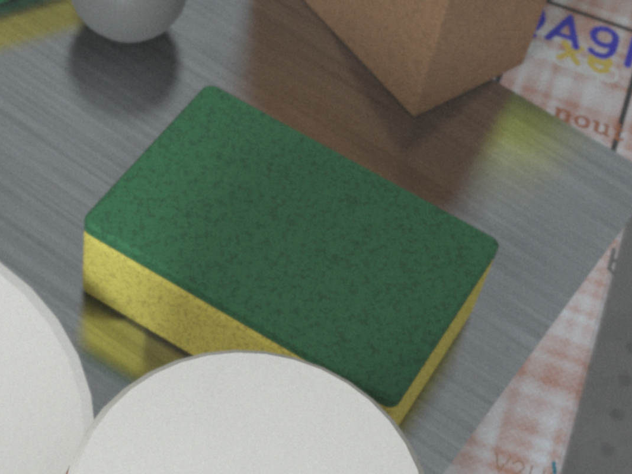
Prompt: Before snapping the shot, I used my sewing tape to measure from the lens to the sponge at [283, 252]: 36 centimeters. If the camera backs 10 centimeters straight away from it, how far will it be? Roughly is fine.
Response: That comes to 46 centimeters.

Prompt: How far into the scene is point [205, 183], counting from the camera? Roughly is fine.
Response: The camera is 37 centimeters from point [205, 183].

